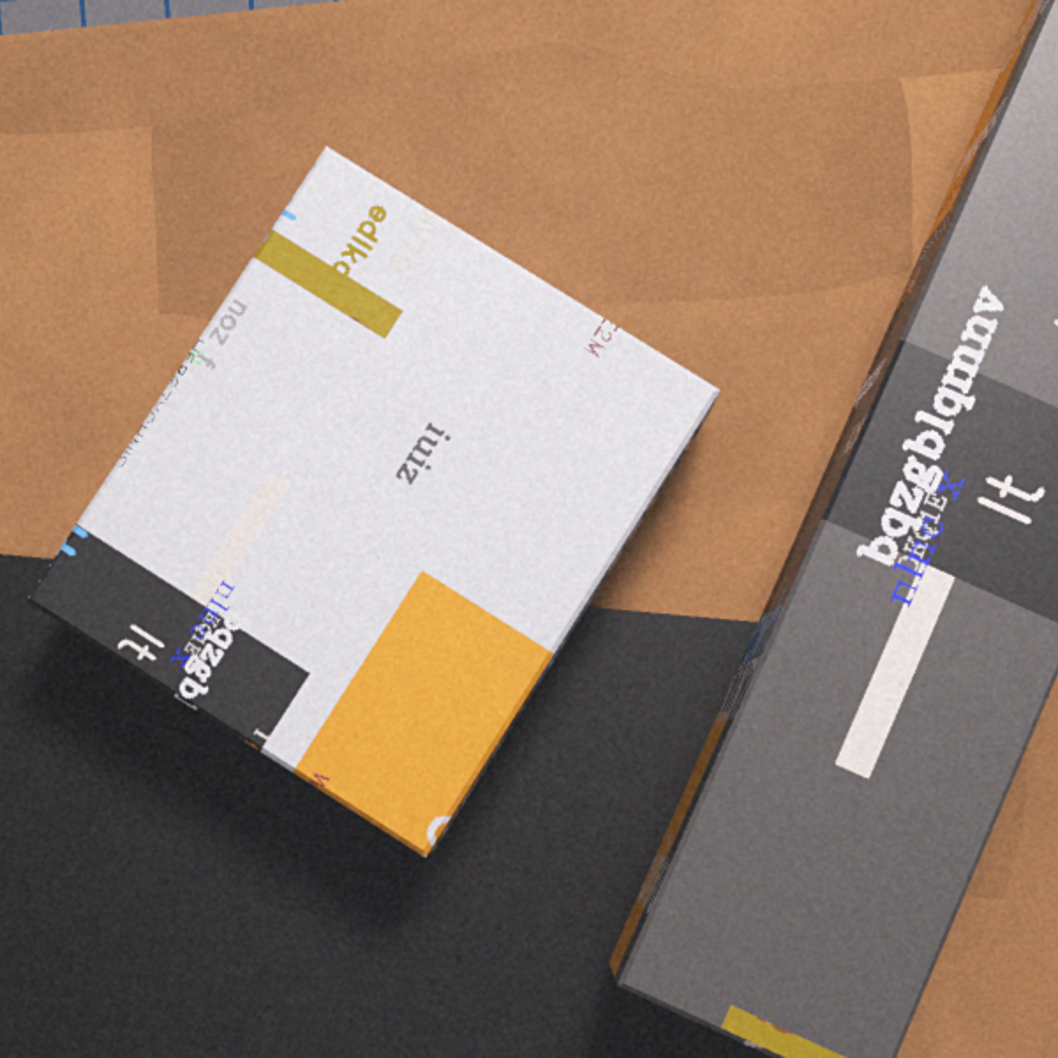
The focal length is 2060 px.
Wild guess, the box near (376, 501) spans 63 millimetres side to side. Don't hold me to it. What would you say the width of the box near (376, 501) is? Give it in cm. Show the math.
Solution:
Distance ≈ 32.6 cm
Edges: (179, 371), (575, 625)
Span in pixels = sqrt((575 - 179)^2 + (625 - 371)^2) = 470 px
Actual span = distance * span in pixels / focal length = 32.6 * 470 / 2060 = 7.4 cm
